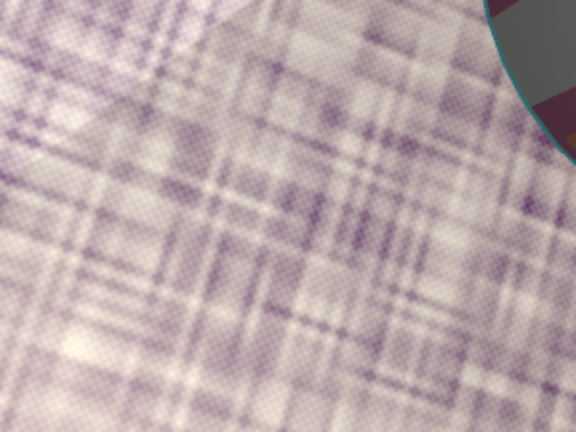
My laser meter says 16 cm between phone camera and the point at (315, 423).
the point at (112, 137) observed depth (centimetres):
16
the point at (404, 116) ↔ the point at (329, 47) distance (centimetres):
2
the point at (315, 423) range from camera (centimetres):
16
